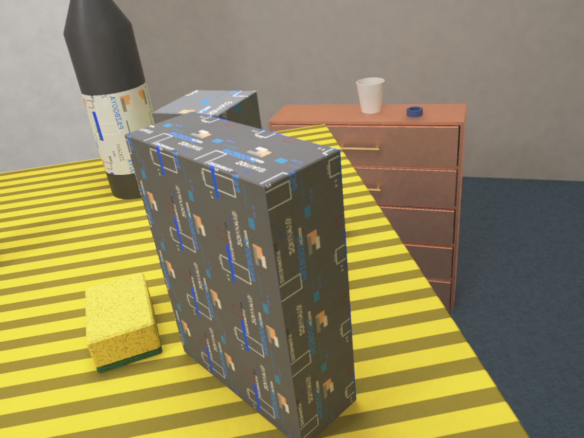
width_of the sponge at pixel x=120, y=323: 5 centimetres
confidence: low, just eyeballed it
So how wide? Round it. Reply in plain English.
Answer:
Looks like 6 centimetres.
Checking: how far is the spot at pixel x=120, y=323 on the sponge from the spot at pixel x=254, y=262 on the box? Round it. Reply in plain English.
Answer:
I'd say 20 centimetres.
